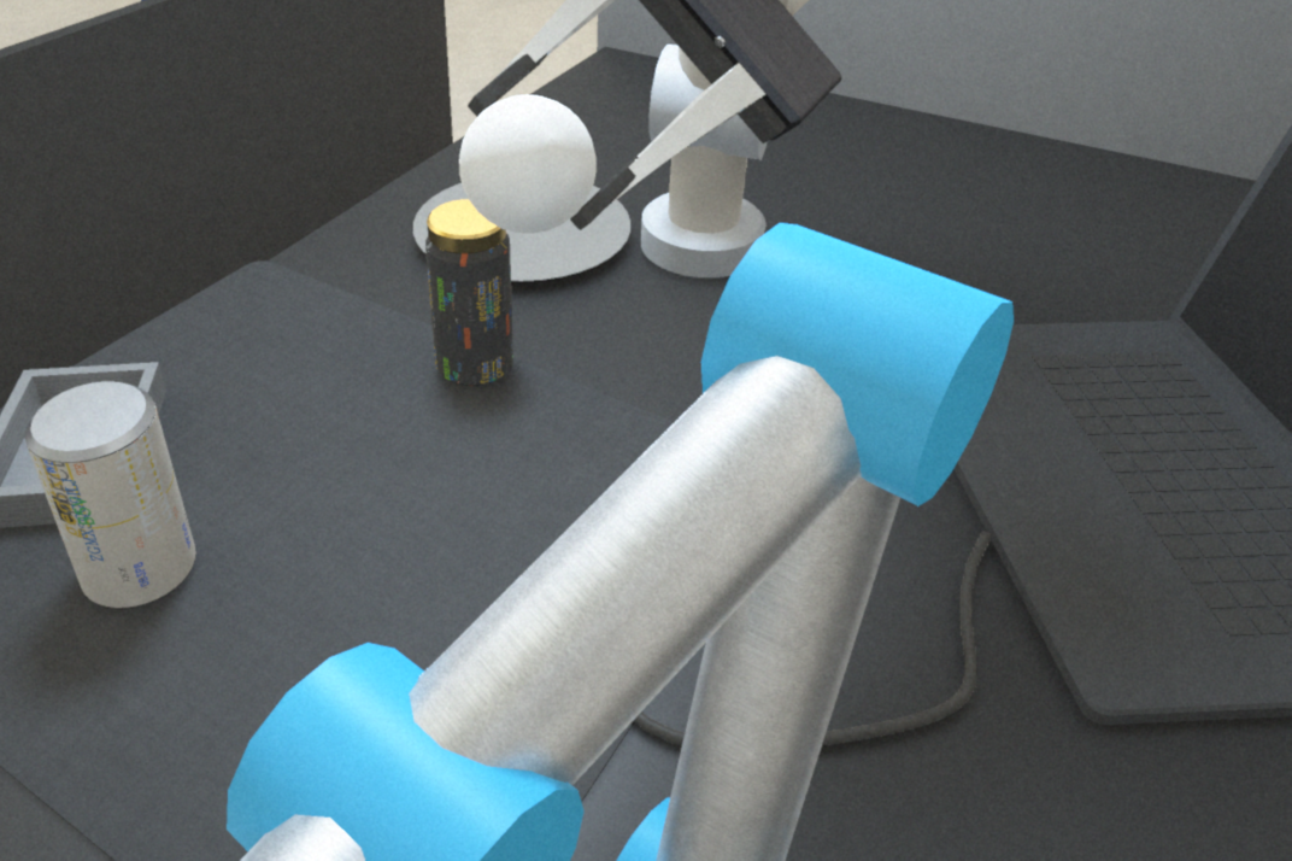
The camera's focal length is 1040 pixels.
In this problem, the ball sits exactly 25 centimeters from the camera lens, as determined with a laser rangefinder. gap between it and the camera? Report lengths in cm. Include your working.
Depth ≈ 25.0 cm (from the question)
Answer: 25.0 cm
